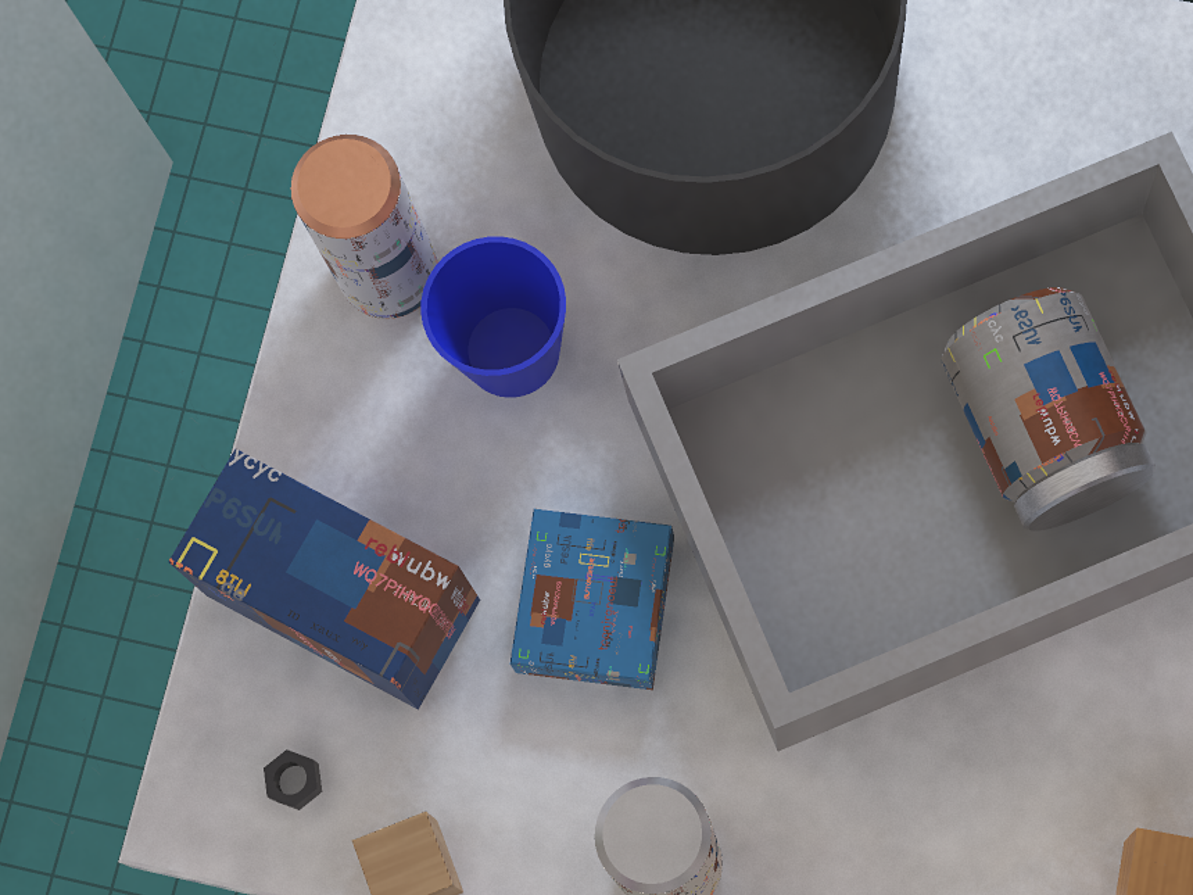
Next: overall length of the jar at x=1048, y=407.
0.11 m end to end.

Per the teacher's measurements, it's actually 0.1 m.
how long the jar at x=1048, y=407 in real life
It's 0.1 m long.

